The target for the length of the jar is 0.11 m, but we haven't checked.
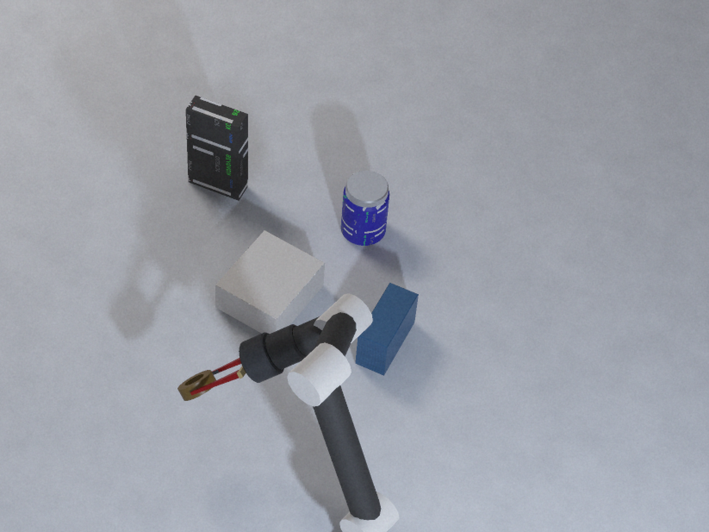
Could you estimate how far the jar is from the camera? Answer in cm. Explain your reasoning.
Actual size ≈ 12.6 cm
Opposite edges: (362, 245), (368, 170)
Size in pixels = sqrt((368 - 362)^2 + (245 - 170)^2) = 75 px
Focal length ≈ 1710 px
Depth = focal length * actual size / size in pixels = 1710 * 12.6 / 75 = 287.3 cm
